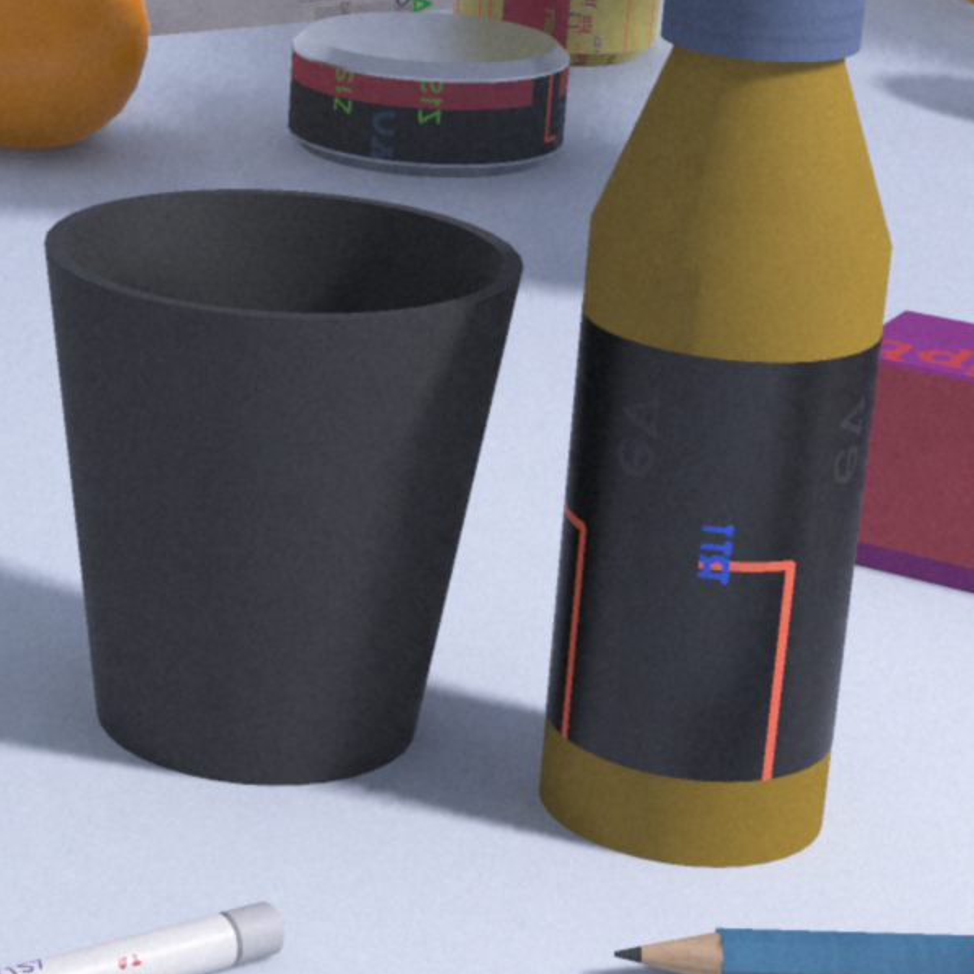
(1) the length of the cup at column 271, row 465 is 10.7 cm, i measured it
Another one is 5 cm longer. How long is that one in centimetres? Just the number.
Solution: 15.7
